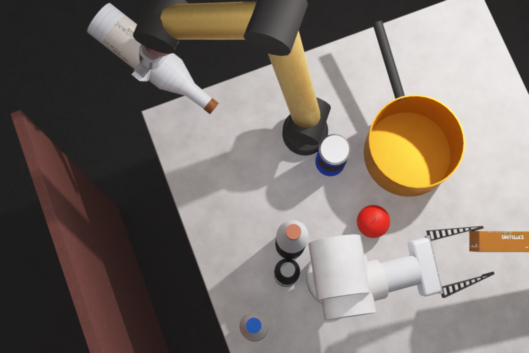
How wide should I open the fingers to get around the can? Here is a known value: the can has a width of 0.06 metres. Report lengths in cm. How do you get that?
True span = 6.0 cm, as given
No estimate is needed, so the answer is 6.0 cm.
